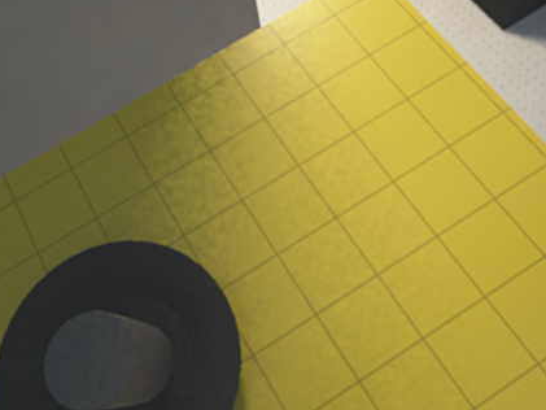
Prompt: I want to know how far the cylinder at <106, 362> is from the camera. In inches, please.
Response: 10.2 in.

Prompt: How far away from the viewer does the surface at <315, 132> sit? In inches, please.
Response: 14.8 in.

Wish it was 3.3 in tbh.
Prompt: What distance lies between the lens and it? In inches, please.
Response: 14.8 in.

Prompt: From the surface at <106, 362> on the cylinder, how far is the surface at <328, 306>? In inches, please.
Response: 6 in.

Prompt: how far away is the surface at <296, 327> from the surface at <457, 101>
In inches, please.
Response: 8.7 in.

